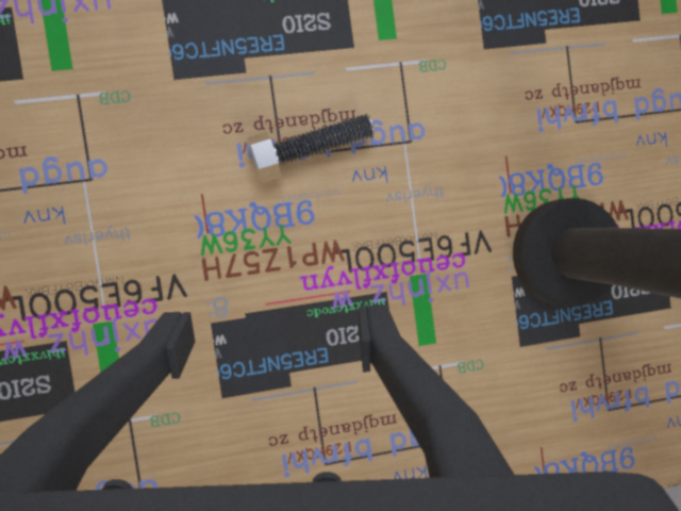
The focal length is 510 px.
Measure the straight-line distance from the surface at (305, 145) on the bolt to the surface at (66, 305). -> About 21.8 cm
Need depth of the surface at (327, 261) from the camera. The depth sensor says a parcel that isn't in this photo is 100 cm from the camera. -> About 41.4 cm
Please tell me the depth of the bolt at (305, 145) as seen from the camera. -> About 38.5 cm
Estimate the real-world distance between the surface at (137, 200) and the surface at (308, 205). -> About 13.1 cm
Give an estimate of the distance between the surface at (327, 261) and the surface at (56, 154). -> About 21.9 cm
